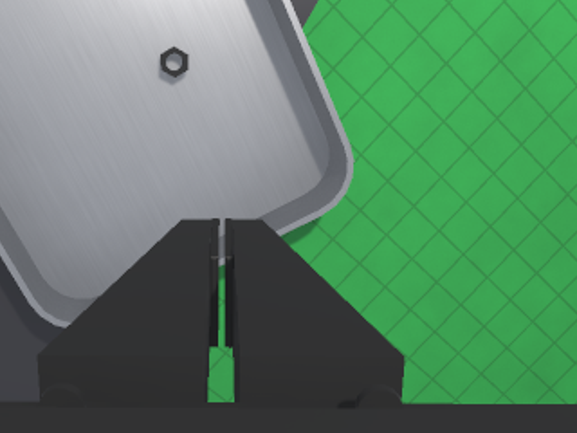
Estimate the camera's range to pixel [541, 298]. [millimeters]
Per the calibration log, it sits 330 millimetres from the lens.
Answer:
330 millimetres
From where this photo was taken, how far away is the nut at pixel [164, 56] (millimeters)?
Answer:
About 249 millimetres
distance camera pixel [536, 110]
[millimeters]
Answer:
About 302 millimetres
